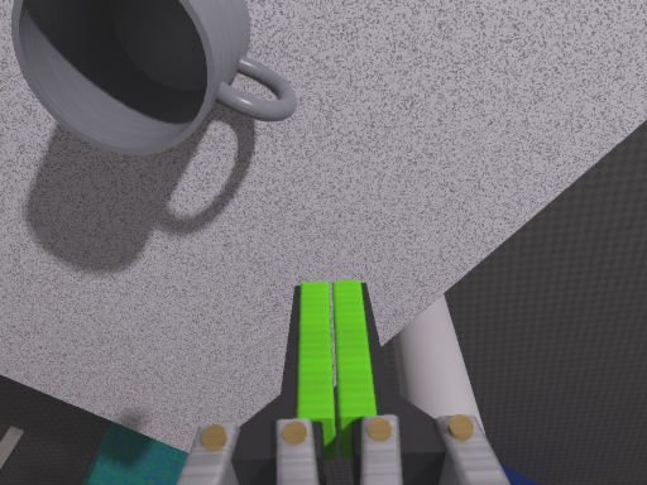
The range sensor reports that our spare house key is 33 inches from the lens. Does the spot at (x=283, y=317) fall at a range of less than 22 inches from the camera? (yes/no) yes
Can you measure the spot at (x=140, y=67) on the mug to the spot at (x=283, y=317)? 8.7 inches
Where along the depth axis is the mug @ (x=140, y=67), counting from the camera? 11.3 inches
